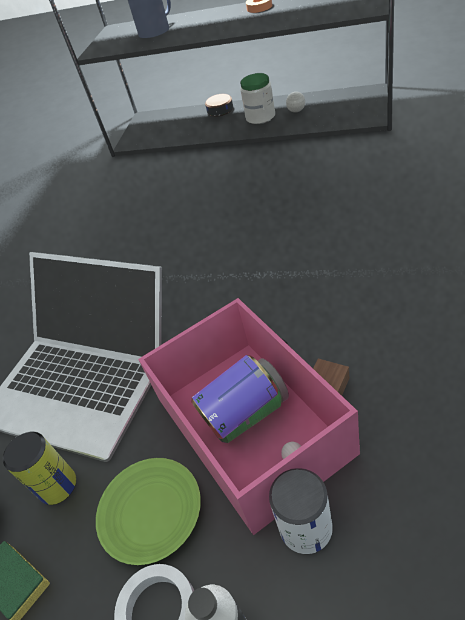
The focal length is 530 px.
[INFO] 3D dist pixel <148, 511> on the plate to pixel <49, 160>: 128 centimetres.
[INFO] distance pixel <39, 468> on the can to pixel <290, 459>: 37 centimetres.
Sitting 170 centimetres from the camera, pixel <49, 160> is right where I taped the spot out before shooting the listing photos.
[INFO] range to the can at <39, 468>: 78 centimetres.
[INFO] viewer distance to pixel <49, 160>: 170 centimetres.
